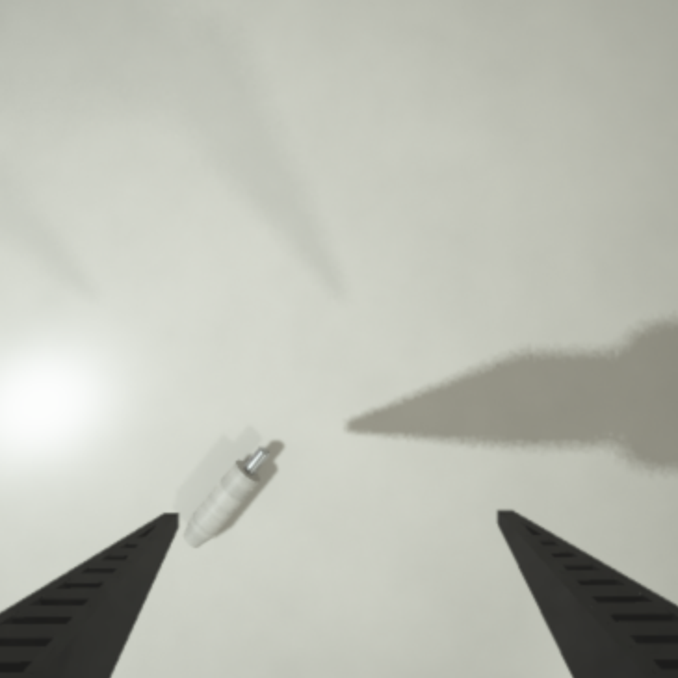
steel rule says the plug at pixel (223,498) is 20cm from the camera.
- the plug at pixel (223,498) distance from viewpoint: 20cm
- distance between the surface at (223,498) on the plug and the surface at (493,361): 11.5cm
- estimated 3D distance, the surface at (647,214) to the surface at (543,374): 7.5cm
